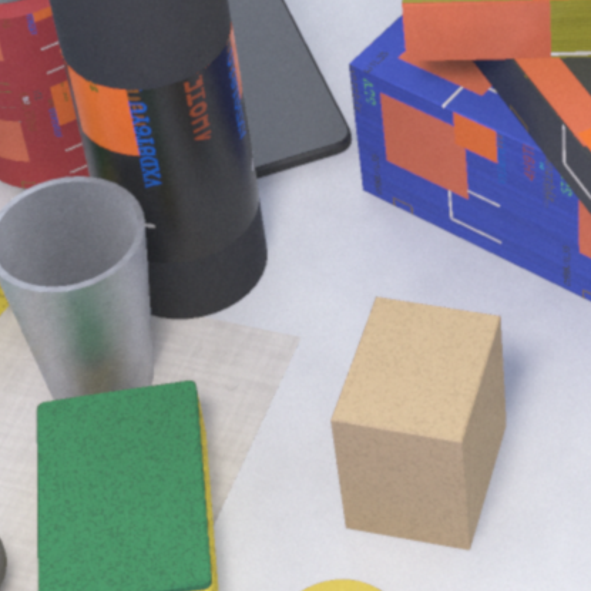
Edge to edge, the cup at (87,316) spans 6 cm.
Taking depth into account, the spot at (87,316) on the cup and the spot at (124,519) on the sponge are 8.8 cm apart.
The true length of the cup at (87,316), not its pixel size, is 9.6 cm.
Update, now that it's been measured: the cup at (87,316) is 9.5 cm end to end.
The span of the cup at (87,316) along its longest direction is 9.5 cm.
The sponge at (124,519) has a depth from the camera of 88.7 cm.
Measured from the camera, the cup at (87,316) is 91.4 cm away.
